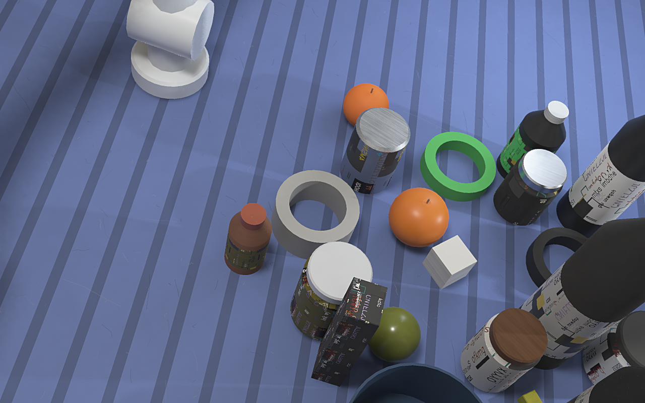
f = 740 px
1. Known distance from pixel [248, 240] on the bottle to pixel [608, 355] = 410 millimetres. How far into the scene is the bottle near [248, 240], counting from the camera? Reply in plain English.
Depth: 773 millimetres.
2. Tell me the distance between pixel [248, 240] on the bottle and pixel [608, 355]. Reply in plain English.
I get 410 millimetres.
